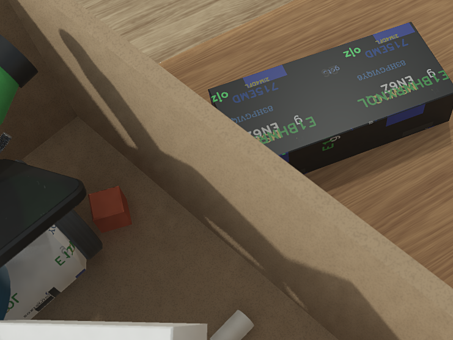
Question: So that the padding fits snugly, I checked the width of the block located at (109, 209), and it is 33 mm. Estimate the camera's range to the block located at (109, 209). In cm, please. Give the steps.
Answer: Physical span = 3.3 cm (as stated)
Edges: (92, 214), (127, 204)
Apparent span = √((127 - 92)² + (214 - 204)²) = 36 px
Focal length ≈ 590 px
Depth = focal length · physical span / apparent span = 590 · 3.3 / 36 = 54.1 cm
